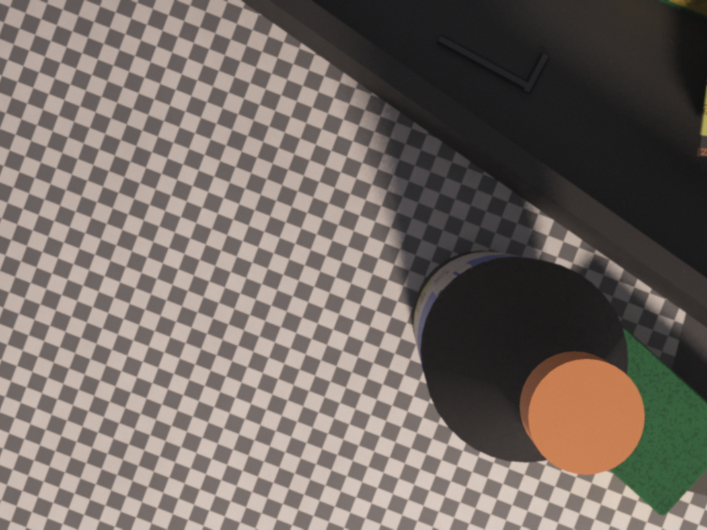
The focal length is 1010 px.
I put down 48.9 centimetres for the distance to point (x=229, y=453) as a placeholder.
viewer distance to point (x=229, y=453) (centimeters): 56.8
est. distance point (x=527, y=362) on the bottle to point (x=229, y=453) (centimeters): 31
